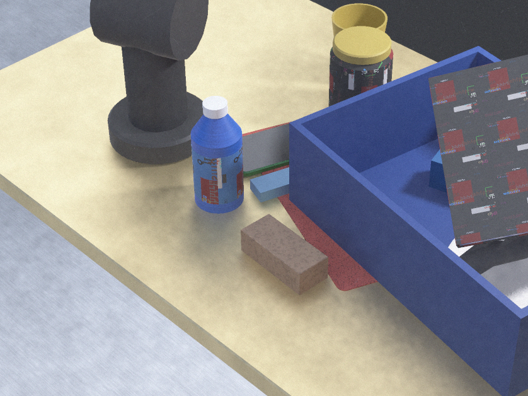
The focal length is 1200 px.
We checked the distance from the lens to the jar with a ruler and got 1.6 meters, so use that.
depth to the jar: 1.6 meters.
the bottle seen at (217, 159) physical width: 0.06 meters.
